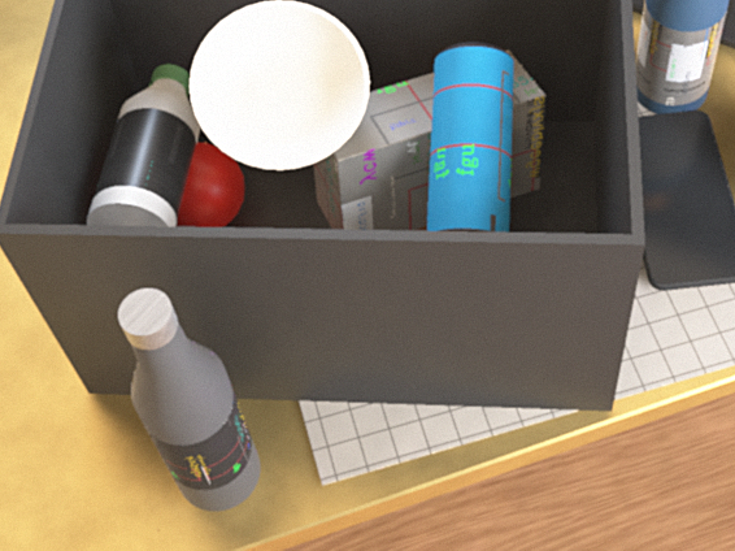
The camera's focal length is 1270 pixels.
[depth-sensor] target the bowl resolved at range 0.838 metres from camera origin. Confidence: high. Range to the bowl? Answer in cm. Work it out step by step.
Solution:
Depth ≈ 83.8 cm, as given
Answer: 83.8 cm
